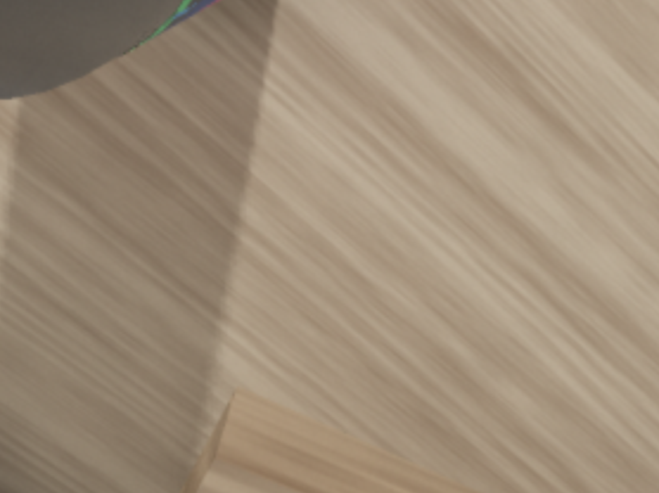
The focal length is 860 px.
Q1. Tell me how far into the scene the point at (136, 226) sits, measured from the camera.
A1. 18.2 cm

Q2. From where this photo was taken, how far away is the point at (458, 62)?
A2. 16.5 cm

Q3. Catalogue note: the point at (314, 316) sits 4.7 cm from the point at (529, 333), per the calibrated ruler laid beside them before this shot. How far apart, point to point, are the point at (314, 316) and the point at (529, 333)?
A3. 4.7 cm

